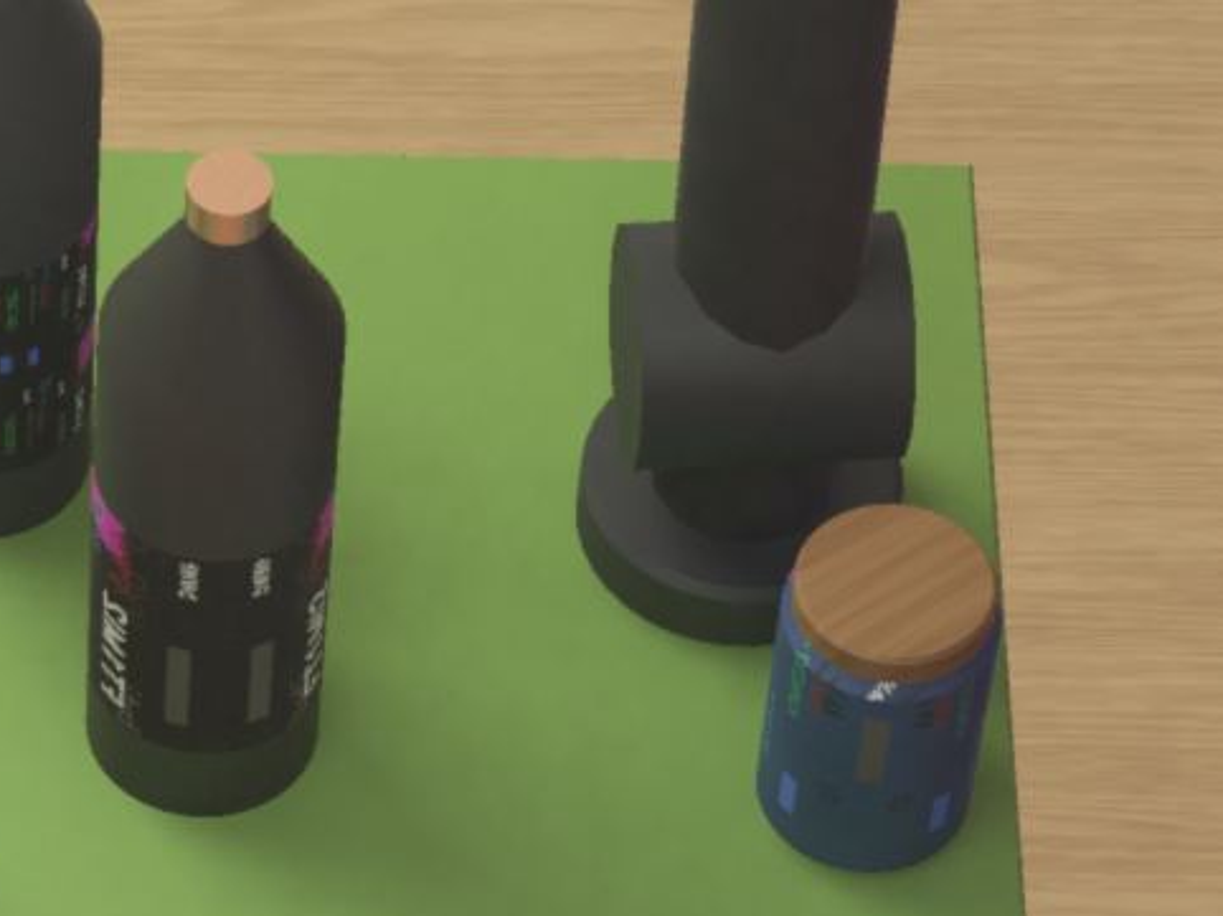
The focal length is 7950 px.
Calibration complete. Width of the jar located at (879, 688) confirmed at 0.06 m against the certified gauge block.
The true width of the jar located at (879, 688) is 0.06 m.
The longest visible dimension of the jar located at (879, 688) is 0.11 m.
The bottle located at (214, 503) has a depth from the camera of 2.18 m.
